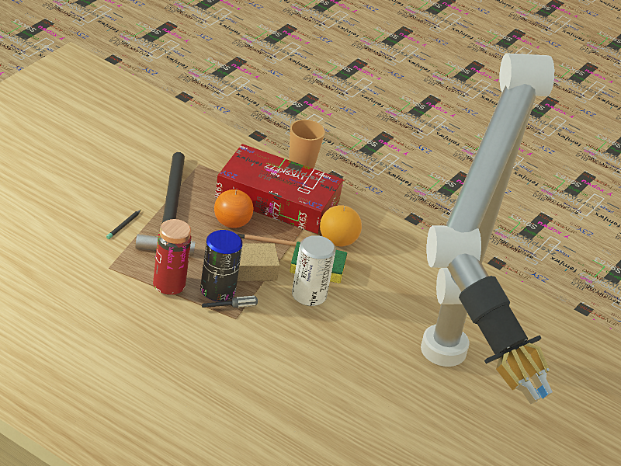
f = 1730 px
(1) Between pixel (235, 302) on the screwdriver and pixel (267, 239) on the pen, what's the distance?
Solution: It comes to 0.7 ft.
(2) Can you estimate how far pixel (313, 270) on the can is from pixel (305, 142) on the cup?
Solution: approx 1.2 ft
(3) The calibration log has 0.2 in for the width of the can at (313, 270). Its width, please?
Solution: 0.2 in can't be right. It looks like about 0.2 ft.
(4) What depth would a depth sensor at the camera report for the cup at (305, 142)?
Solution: The camera is 11.2 ft from the cup at (305, 142).
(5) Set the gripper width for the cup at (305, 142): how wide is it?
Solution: Somewhere near 0.2 ft.
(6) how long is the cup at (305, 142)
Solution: Around 0.3 ft long.
